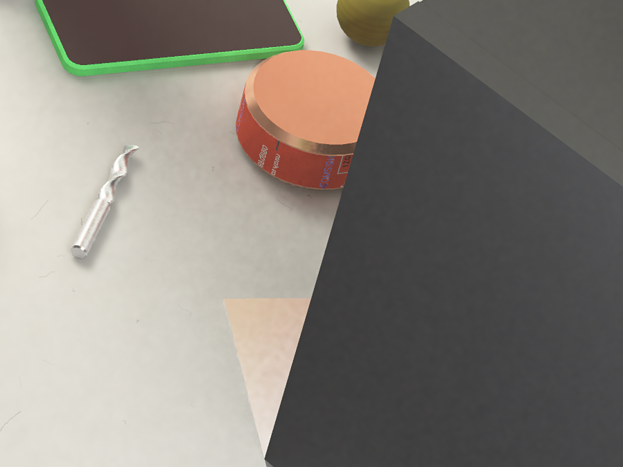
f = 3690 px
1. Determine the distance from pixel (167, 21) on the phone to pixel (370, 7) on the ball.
Roughly 0.12 m.
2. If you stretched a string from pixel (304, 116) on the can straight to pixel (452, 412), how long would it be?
Roughly 0.31 m.
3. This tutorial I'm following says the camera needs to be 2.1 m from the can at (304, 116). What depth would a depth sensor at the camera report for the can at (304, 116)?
Roughly 2.05 m.
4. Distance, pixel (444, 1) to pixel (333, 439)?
Roughly 0.26 m.
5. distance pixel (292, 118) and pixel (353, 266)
Roughly 0.27 m.
